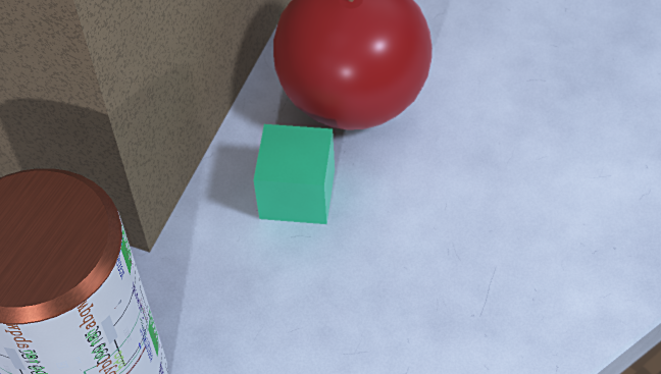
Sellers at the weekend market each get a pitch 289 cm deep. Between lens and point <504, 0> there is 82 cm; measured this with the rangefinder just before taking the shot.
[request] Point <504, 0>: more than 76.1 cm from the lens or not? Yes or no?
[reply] yes
